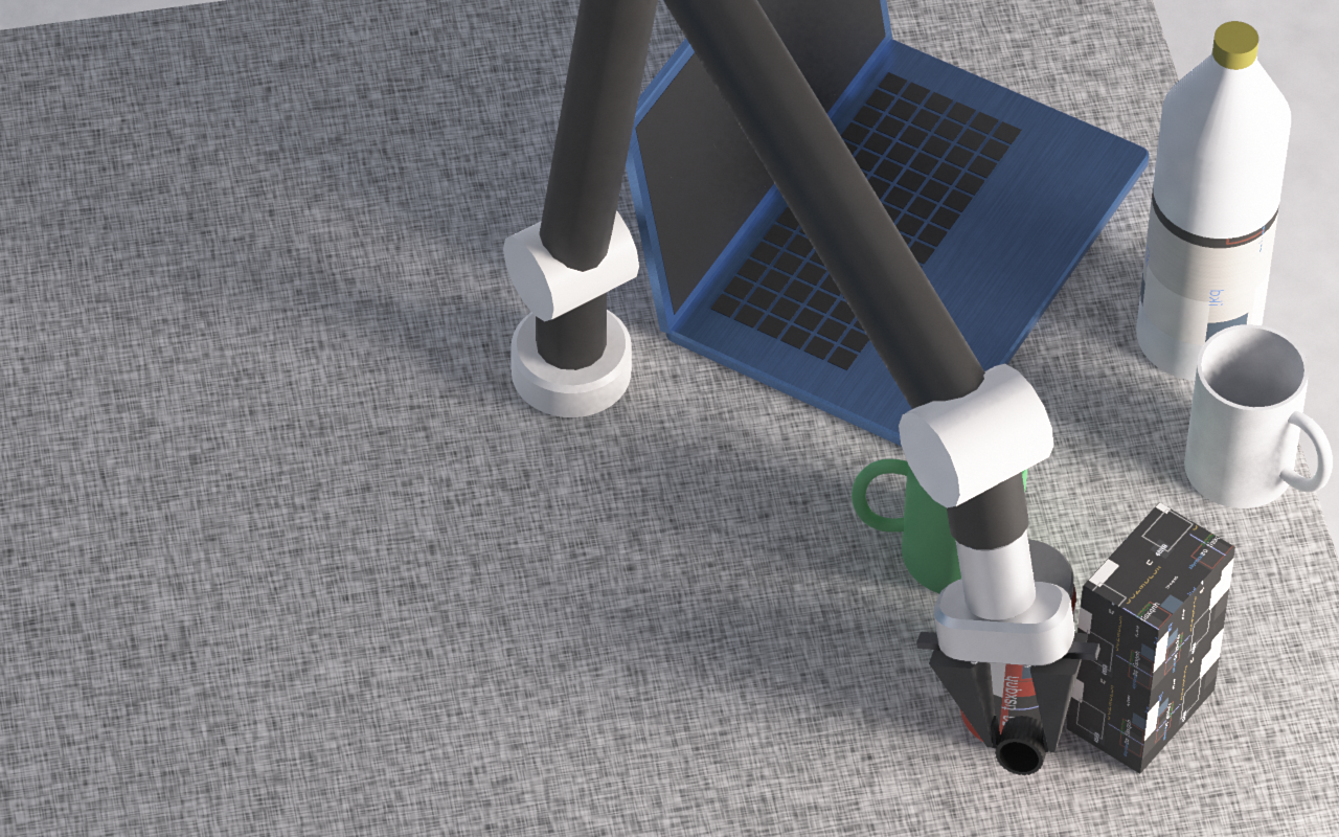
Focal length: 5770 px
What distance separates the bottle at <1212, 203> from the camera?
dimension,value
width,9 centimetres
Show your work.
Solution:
Real size ~ 9.0 cm (your figure)
Opposite edges: (1152, 191), (1277, 209)
Size in pixels = sqrt((1277 - 1152)**2 + (209 - 191)**2) = 126 px
Distance = focal length * real size / size in pixels = 5770 * 9.0 / 126 = 412.1 cm
